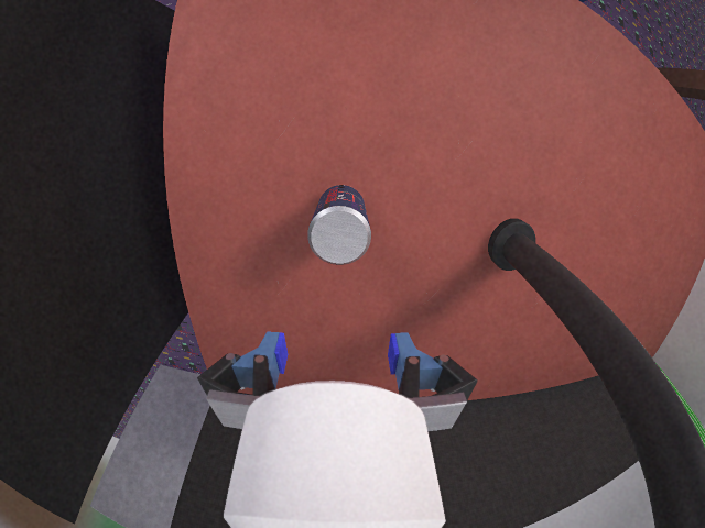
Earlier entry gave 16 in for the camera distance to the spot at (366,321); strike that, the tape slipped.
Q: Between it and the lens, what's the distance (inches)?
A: 19 in
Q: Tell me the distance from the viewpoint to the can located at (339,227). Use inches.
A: 10.7 in
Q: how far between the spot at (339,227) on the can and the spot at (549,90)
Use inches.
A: 15.9 in
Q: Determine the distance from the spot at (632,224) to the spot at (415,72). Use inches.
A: 23.7 in
